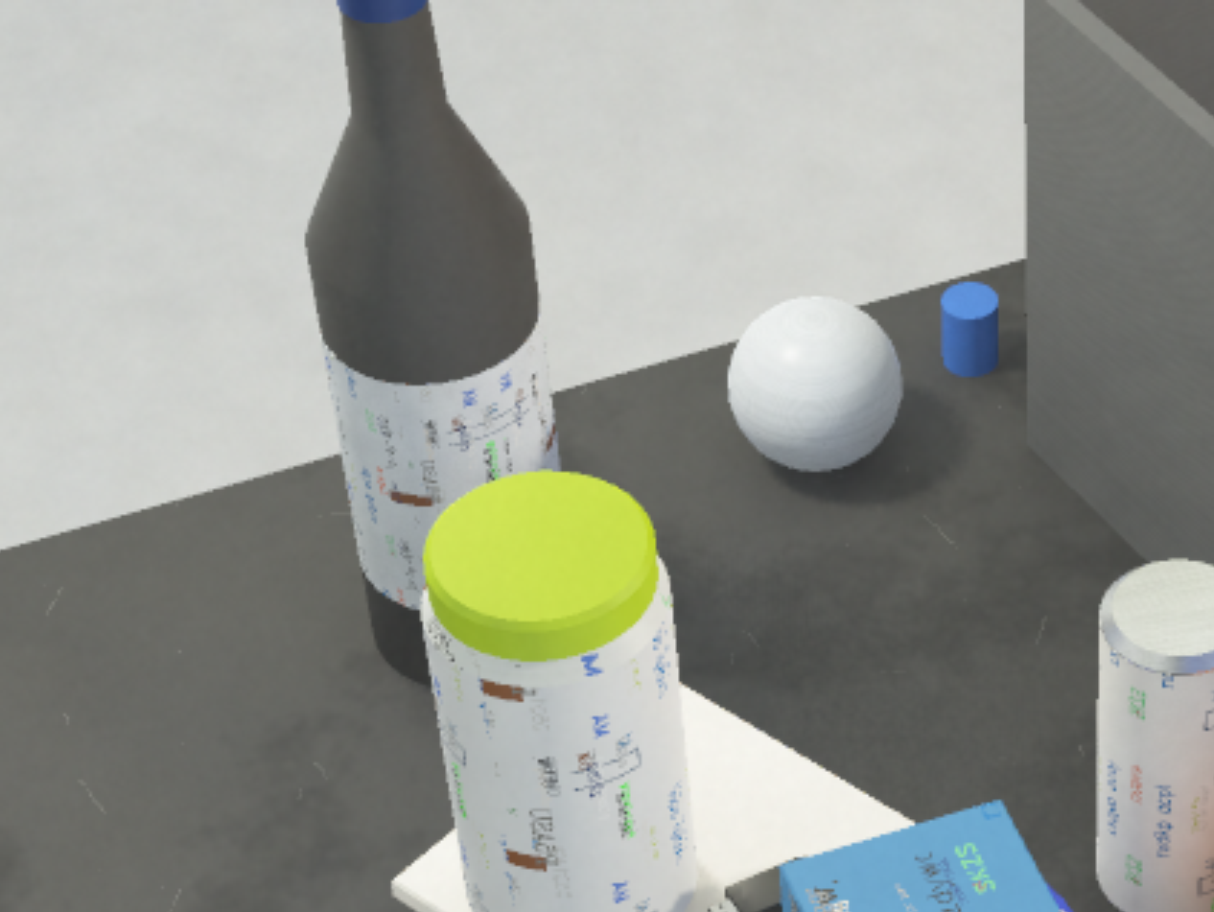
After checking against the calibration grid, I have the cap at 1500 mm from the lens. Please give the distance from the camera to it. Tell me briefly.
The answer is 1500 mm.
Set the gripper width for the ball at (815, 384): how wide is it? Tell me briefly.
61 mm
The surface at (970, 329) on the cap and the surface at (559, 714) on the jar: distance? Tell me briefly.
I get 516 mm.
